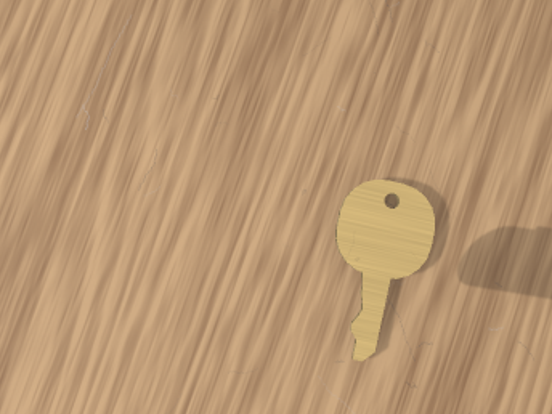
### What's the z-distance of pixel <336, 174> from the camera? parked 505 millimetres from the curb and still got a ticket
169 millimetres

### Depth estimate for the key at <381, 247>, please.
165 millimetres

